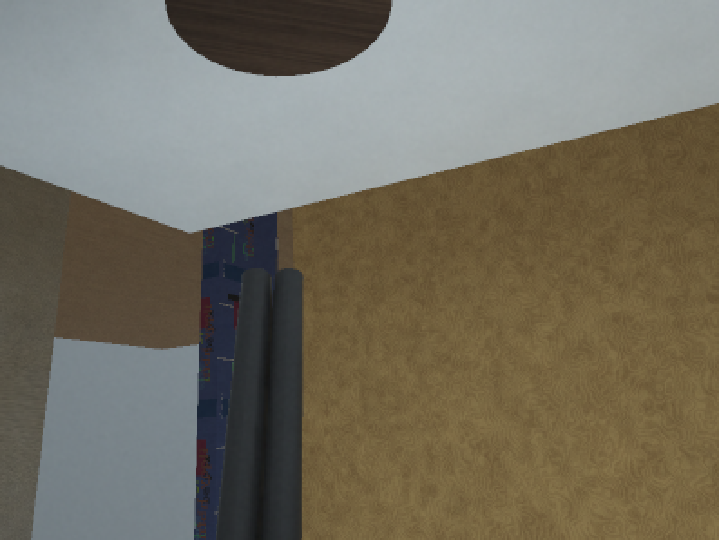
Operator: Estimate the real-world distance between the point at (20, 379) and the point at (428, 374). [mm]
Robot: 428 mm
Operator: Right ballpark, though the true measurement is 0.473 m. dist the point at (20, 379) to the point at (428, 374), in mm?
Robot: 473 mm
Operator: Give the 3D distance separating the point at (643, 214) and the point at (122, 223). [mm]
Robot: 2329 mm
